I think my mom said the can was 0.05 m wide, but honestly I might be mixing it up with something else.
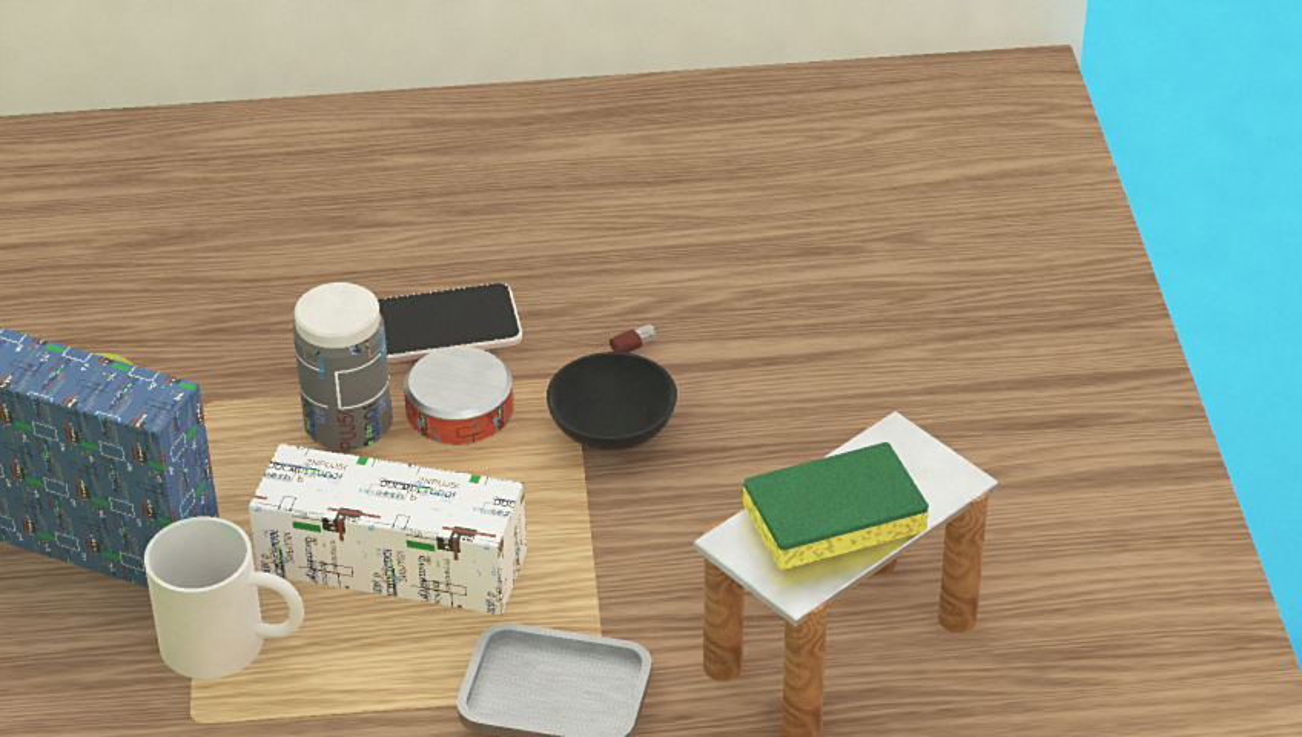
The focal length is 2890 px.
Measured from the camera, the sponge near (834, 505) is 1.97 m away.
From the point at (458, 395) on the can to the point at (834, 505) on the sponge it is 0.39 m.
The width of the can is 0.08 m.
